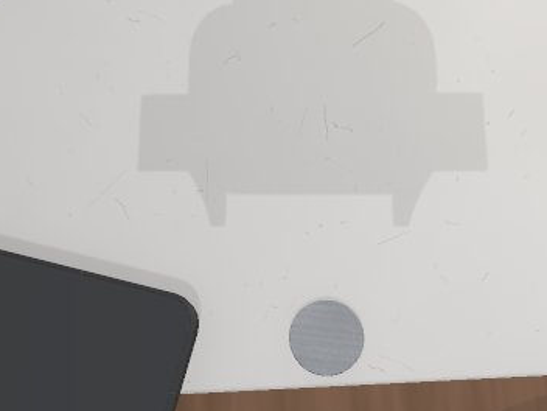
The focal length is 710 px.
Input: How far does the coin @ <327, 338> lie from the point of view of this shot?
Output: 23.2 centimeters
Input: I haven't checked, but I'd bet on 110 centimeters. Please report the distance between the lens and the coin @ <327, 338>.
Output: 23.2 centimeters
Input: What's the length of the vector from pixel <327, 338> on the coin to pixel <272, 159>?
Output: 6.7 centimeters
